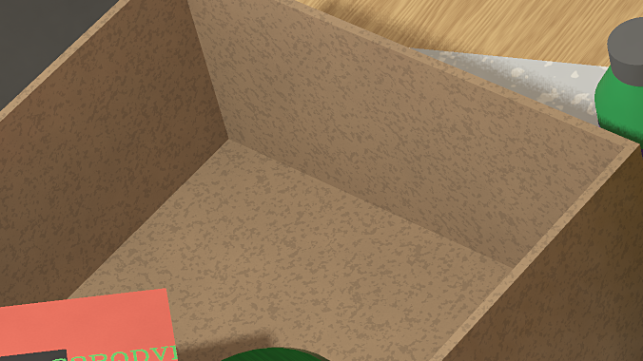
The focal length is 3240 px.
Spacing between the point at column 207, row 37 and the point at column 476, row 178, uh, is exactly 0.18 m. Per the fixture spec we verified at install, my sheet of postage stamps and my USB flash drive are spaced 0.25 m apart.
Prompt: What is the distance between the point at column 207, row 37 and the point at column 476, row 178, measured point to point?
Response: That's given as 0.18 m.

